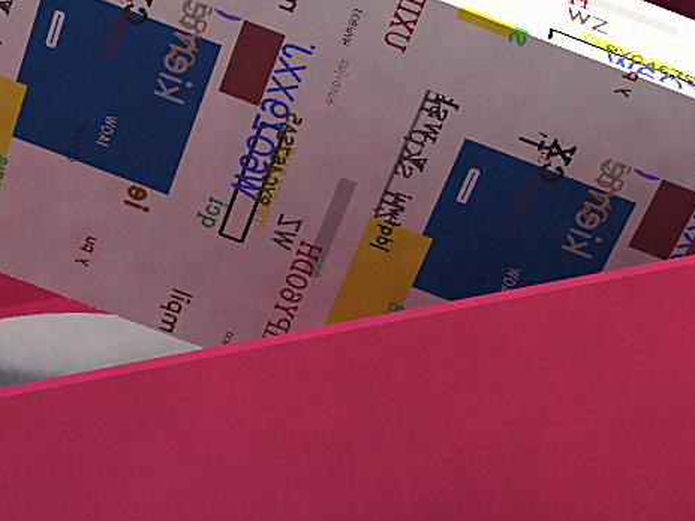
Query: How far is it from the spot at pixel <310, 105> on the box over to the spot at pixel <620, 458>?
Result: Straight line: 18.9 centimeters.
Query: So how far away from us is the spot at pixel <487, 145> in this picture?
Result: It's 97.8 centimeters away.
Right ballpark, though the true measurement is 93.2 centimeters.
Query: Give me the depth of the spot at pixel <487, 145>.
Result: From what you told me, 93.2 centimeters.
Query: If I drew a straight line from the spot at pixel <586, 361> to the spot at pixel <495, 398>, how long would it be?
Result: It comes to 3.3 centimeters.
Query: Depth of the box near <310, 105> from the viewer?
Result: Depth: 93.5 centimeters.
